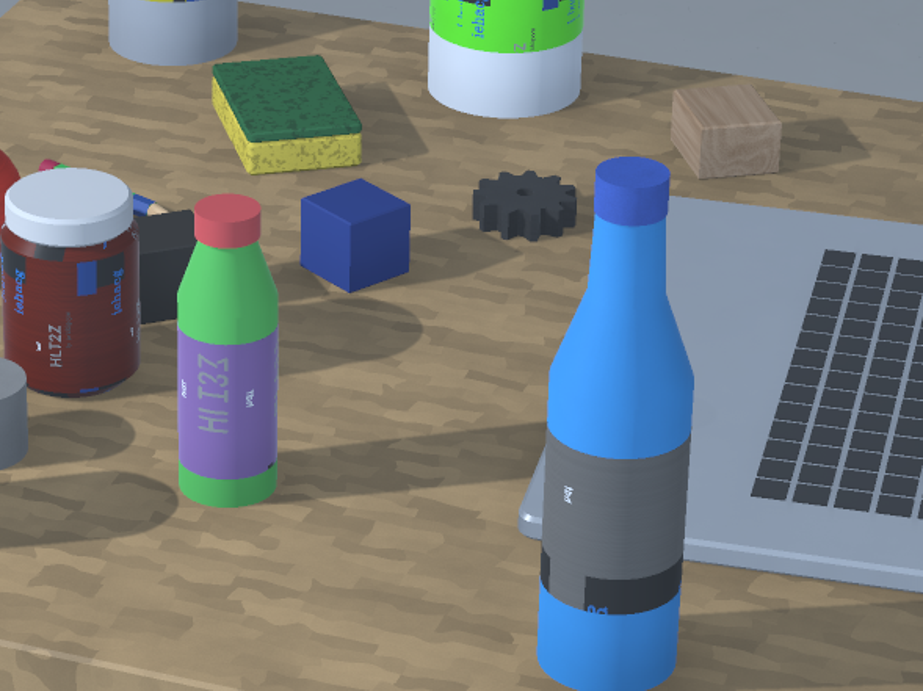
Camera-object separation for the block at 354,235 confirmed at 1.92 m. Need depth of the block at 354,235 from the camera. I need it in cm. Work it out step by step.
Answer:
Depth = 192.0 cm (as stated)
There's nothing to calculate: the depth is 192.0 cm.
